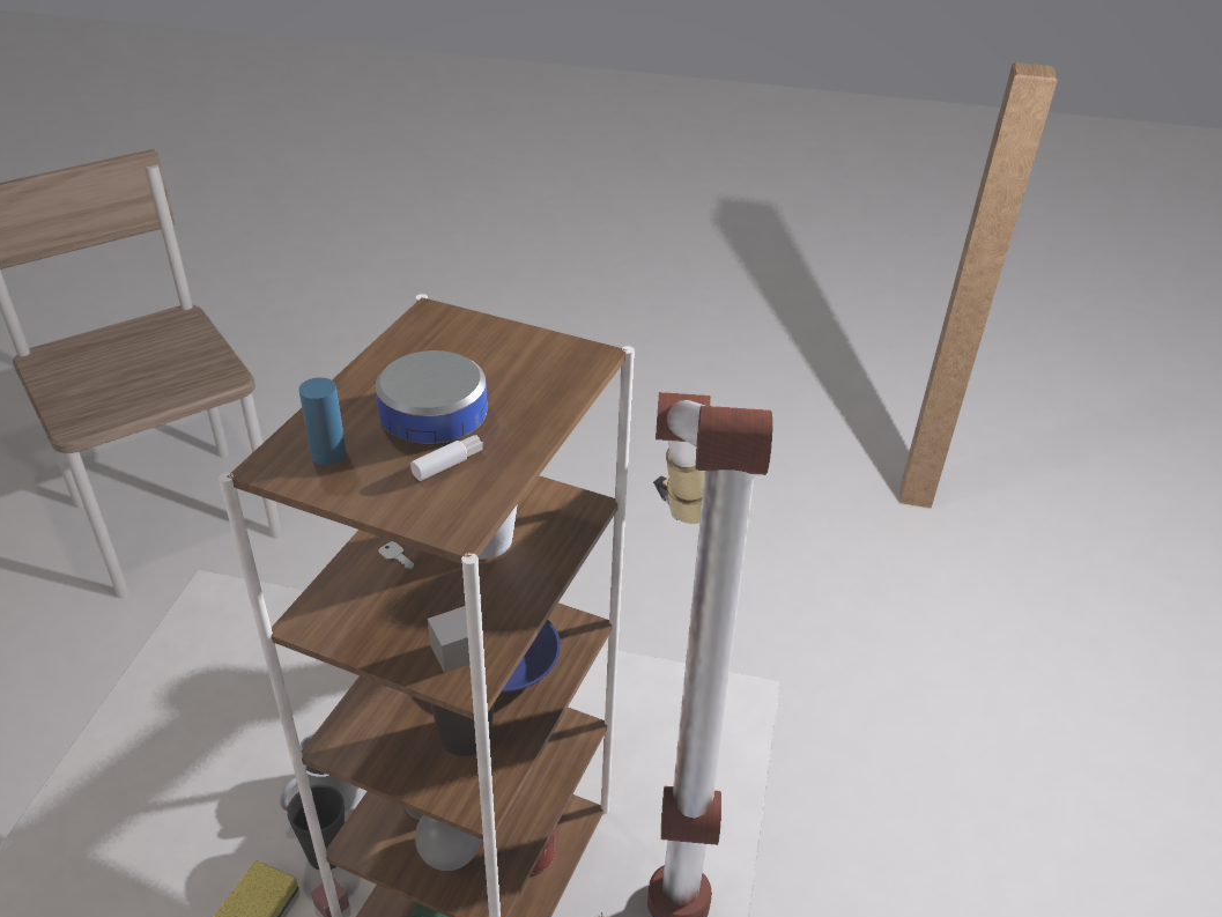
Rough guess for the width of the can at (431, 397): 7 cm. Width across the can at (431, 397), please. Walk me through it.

Distance ≈ 83.7 cm
Edges: (377, 397), (486, 397)
Size in pixels = 486 - 377 = 109 px
Focal length ≈ 1110 px
Real size = distance · size in pixels / focal length = 83.7 · 109 / 1110 = 8.2 cm
